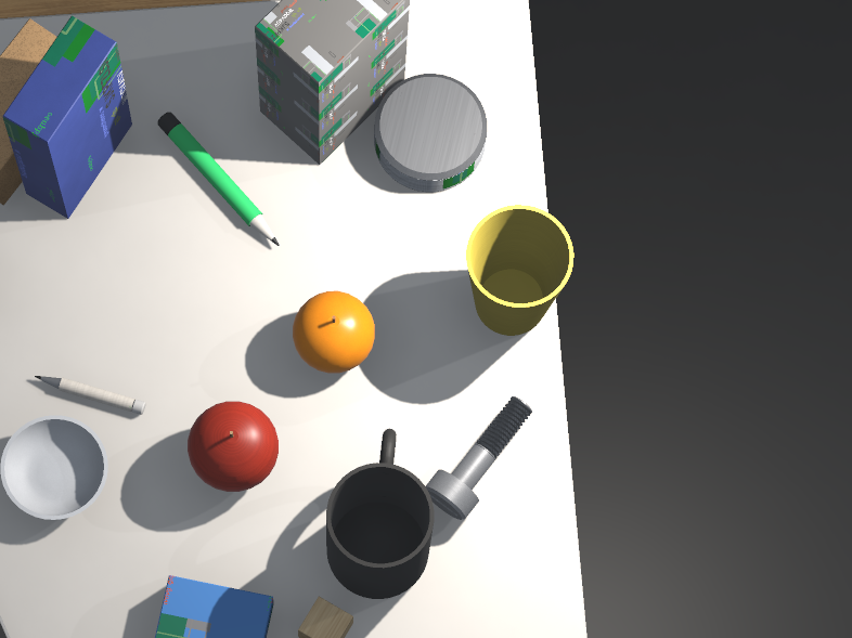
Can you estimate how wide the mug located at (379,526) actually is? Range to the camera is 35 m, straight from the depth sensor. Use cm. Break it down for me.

35 m can't be right, so I'll go by the picture.
Distance from the camera ≈ 210.7 cm
Opposite edges: (326, 513), (434, 513)
Apparent size = 434 - 326 = 108 px
Focal length ≈ 2950 px
Real size = distance from the camera * apparent size / focal length = 210.7 * 108 / 2950 = 7.7 cm
